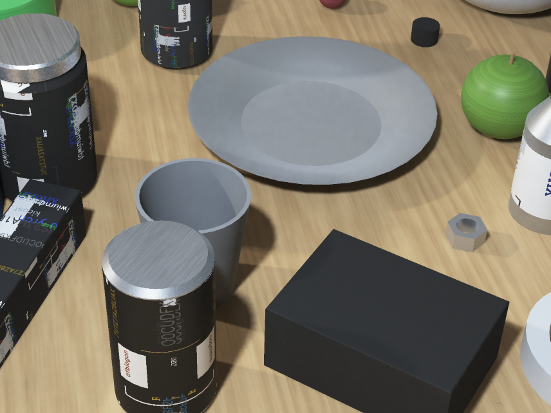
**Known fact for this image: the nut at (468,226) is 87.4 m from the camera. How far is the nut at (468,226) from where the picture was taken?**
I think there's been a mix-up: it looks like 87.4 cm, not 87.4 m.

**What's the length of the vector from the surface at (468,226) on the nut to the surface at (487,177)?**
6.9 cm

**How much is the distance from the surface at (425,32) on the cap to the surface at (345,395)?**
42.7 cm

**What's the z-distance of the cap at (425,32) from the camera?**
105.6 cm

